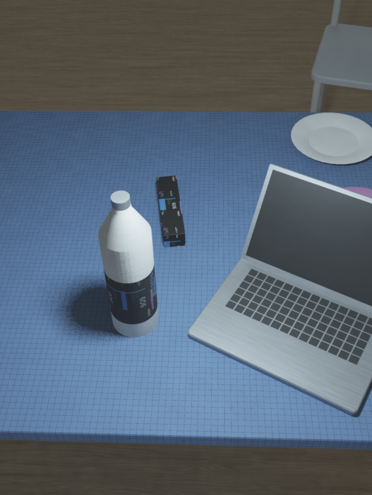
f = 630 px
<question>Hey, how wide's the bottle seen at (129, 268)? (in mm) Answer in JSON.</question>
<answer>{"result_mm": 85}</answer>
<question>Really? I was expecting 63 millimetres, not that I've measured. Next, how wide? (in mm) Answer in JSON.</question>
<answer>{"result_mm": 85}</answer>
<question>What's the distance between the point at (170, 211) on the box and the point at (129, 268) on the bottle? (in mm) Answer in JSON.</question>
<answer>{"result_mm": 344}</answer>
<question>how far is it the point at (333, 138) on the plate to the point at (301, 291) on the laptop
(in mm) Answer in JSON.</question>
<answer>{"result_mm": 527}</answer>
